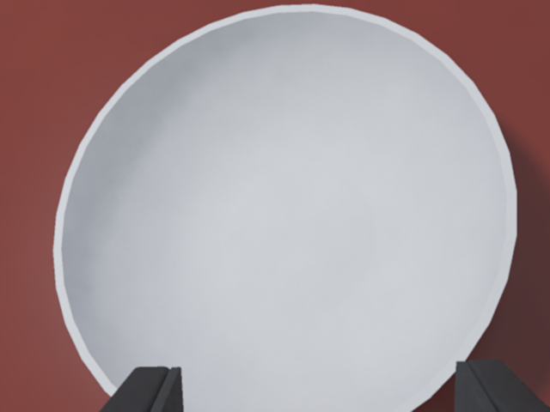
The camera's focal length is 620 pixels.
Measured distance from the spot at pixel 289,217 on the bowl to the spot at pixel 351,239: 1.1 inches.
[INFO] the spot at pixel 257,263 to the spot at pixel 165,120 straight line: 2.8 inches
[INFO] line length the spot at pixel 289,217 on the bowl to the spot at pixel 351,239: 1.1 inches
